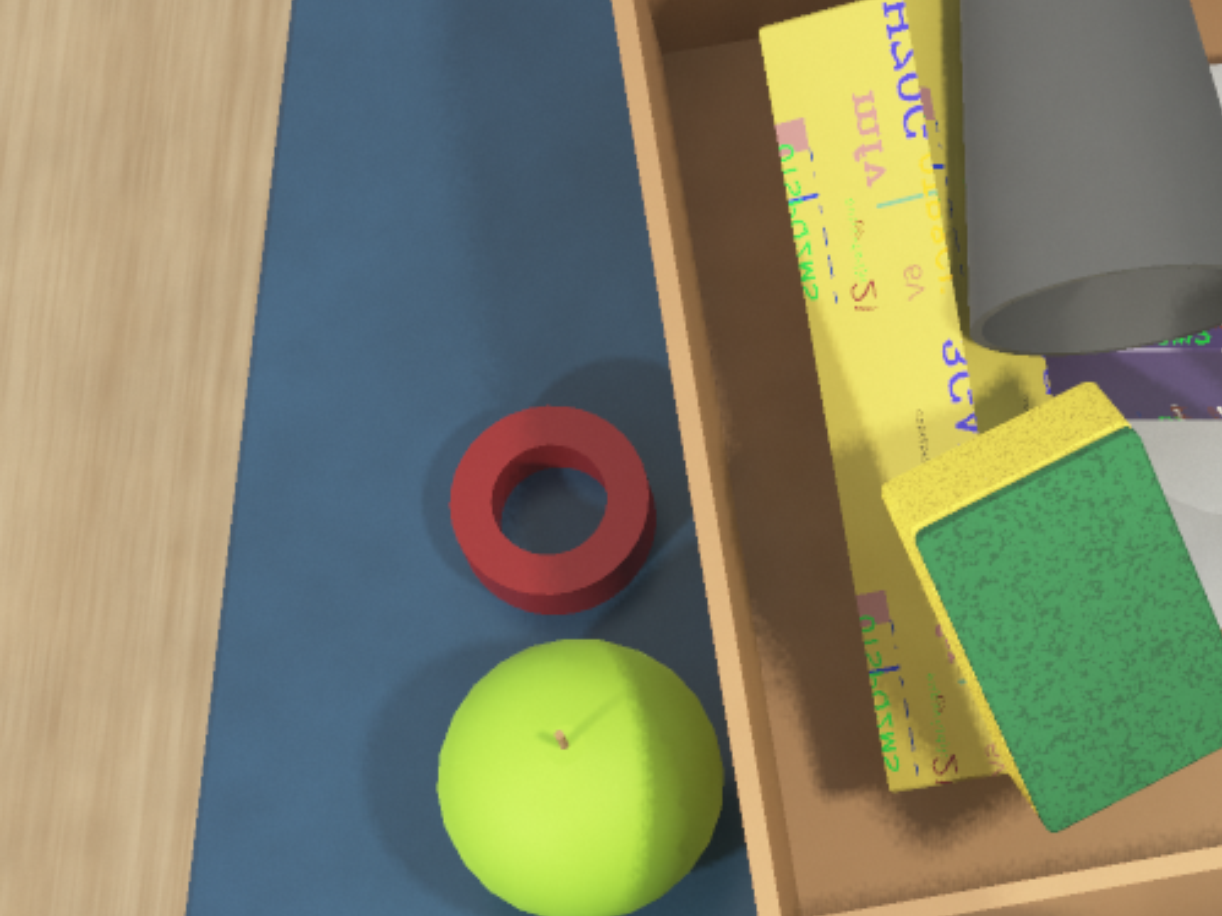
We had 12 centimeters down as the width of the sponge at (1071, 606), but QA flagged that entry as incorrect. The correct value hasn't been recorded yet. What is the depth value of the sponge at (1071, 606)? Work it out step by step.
Real size: about 6.3 cm
Edge pixels: (958, 658), (1188, 554)
Size in pixels = sqrt((1188 - 958)^2 + (658 - 554)^2) = 252 px
Focal length: about 4890 px
Depth = focal length * real size / size in pixels = 4890 * 6.3 / 252 = 122.2 cm
